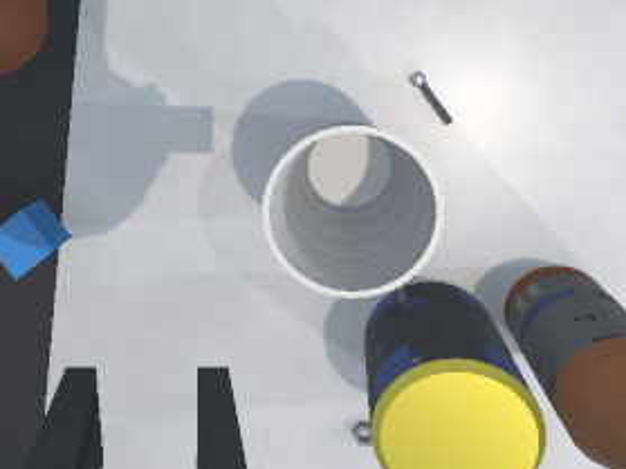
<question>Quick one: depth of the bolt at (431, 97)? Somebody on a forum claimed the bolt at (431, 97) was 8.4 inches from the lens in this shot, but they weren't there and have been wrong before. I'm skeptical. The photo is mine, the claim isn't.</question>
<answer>I'd say 15.2 inches.</answer>
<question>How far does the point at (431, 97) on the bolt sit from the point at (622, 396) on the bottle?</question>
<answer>I get 6.8 inches.</answer>
